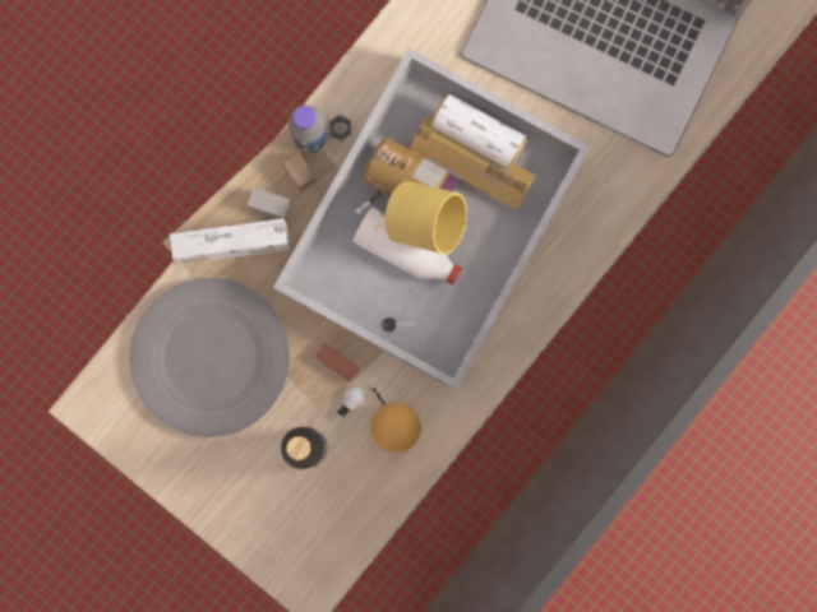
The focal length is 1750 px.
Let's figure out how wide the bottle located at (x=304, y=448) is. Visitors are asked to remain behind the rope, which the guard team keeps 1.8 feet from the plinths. 0.2 feet
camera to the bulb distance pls 8.4 feet
